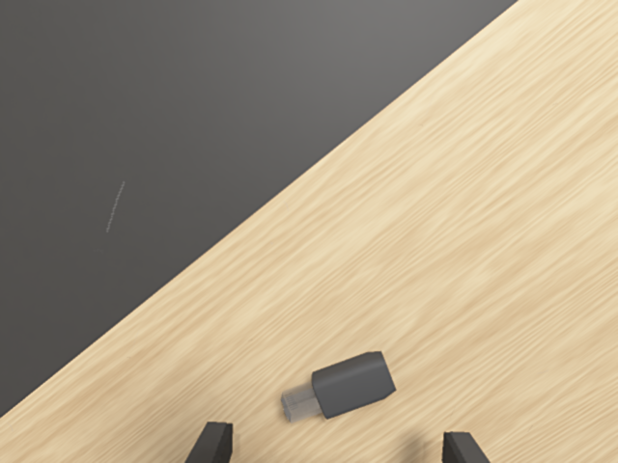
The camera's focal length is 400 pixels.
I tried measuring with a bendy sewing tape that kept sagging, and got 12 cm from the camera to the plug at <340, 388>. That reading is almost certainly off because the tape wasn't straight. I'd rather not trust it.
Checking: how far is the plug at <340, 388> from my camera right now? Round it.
16 cm
